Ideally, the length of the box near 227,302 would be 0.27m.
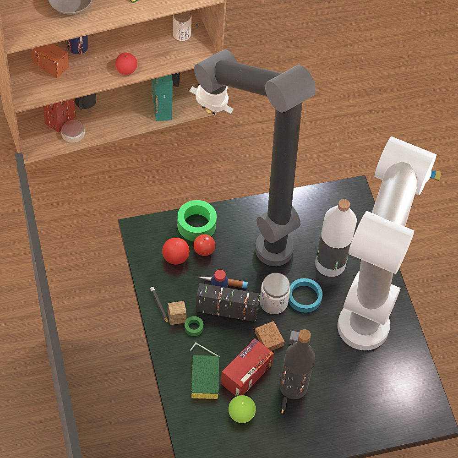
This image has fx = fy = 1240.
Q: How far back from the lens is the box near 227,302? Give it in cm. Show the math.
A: Actual span ≈ 16.8 cm
Endpoints: (196, 297), (257, 307)
Apparent span = √((257 - 196)² + (307 - 297)²) = 62 px
Depth = focal length × actual span / apparent span = 1240 × 16.8 / 62 = 336.0 cm
